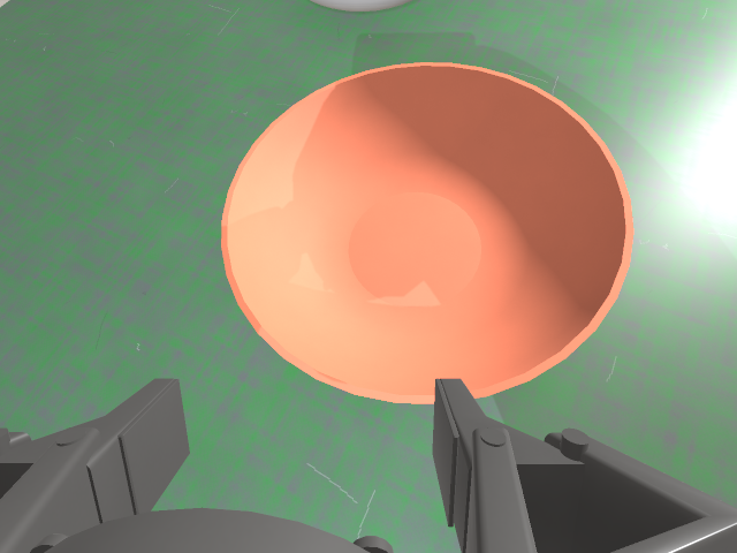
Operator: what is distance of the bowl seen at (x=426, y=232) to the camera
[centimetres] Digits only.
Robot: 22.1
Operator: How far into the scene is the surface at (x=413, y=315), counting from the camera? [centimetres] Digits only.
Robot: 19.9
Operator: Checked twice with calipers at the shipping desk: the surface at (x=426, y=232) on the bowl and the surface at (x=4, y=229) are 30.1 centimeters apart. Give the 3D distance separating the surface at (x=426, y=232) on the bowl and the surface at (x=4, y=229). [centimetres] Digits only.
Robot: 30.1
